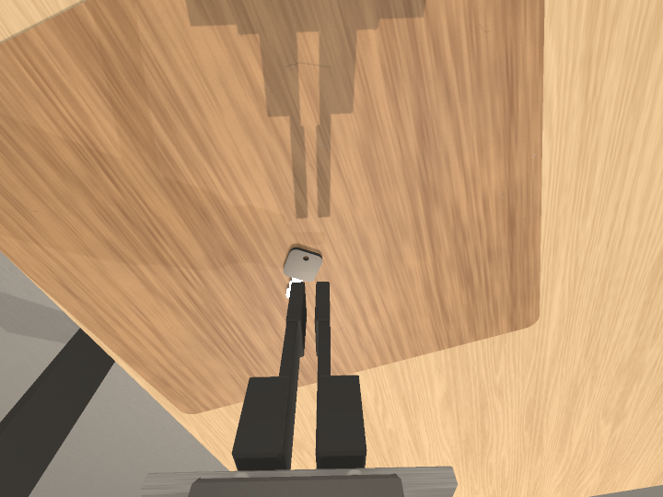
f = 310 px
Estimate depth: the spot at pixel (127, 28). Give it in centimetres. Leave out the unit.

15

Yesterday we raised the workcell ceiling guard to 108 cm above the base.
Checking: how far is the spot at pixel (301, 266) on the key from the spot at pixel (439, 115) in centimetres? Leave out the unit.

13

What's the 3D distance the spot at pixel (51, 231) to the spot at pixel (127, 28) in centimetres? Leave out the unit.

14

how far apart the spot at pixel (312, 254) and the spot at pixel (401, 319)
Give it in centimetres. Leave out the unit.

10

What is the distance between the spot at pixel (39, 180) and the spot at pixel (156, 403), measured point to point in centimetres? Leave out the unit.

187

